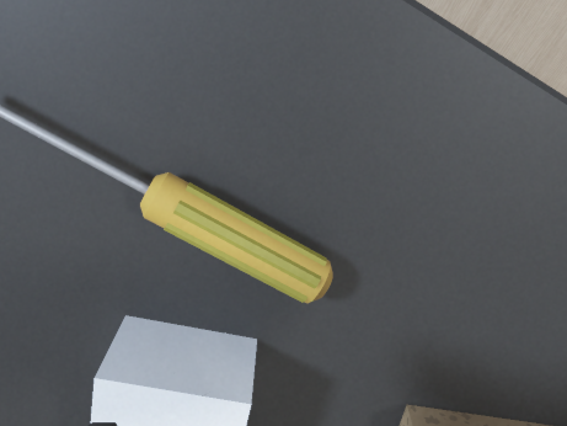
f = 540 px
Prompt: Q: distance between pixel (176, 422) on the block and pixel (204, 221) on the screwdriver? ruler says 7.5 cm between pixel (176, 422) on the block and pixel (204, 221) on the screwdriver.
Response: A string stretched from pixel (176, 422) on the block to pixel (204, 221) on the screwdriver would measure 7.5 cm.

